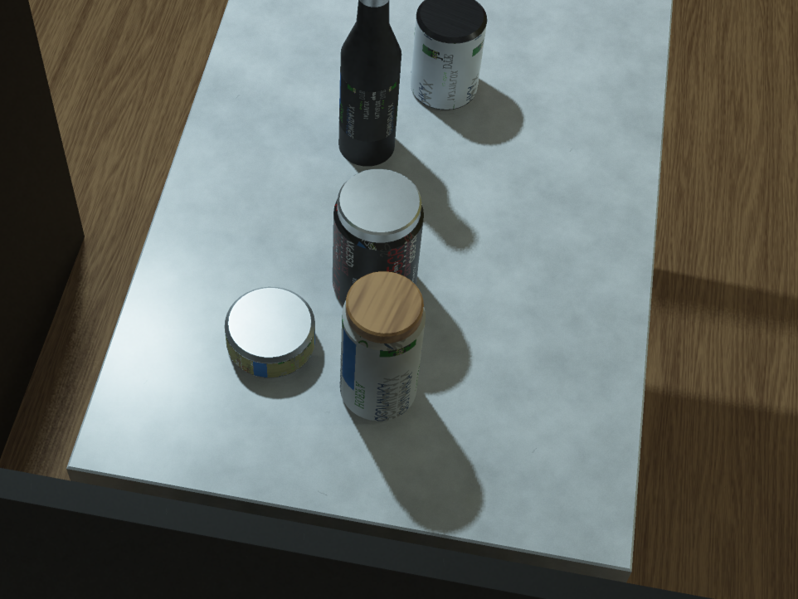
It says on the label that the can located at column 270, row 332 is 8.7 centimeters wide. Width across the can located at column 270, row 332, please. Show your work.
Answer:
Actual size = 8.7 cm (given)
There's nothing to calculate: the width is 8.7 cm.
